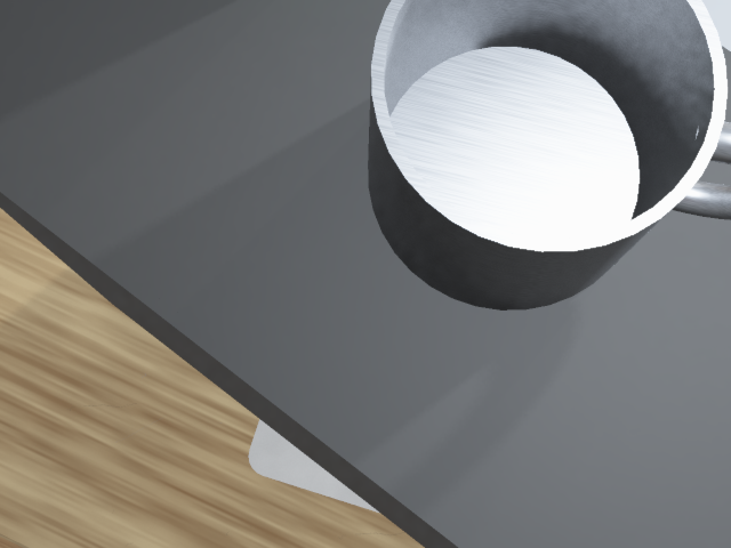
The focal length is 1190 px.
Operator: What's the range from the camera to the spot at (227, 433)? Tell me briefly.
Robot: The camera is 0.795 m from the spot at (227, 433).
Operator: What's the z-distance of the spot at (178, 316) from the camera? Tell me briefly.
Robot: It's about 0.349 m away.
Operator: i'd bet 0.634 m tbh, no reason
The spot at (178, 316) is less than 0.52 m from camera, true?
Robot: Yes.
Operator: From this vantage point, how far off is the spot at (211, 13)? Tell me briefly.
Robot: The depth is 0.368 m.
